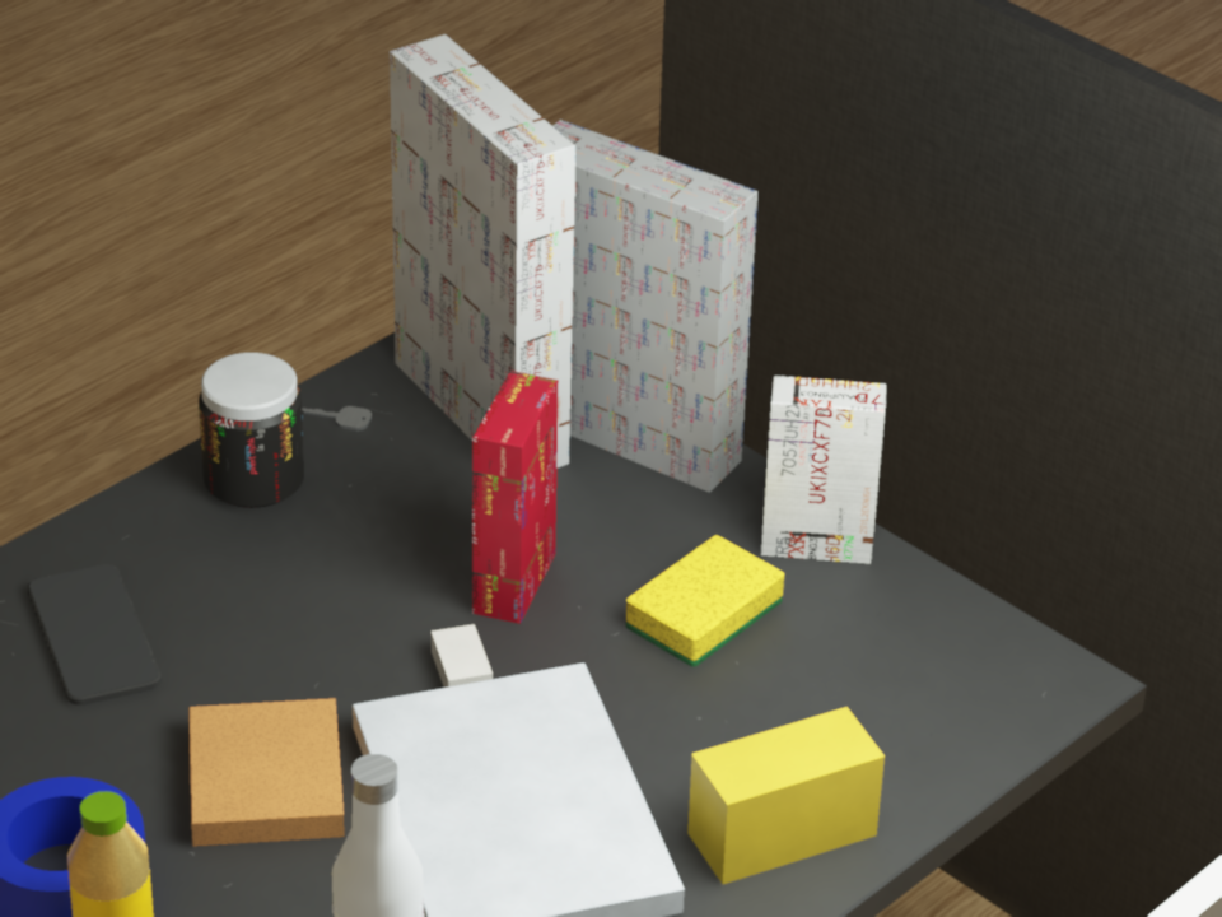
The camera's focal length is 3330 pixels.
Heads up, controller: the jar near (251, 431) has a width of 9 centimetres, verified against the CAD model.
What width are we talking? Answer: 9 centimetres.
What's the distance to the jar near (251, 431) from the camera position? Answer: 293 centimetres.
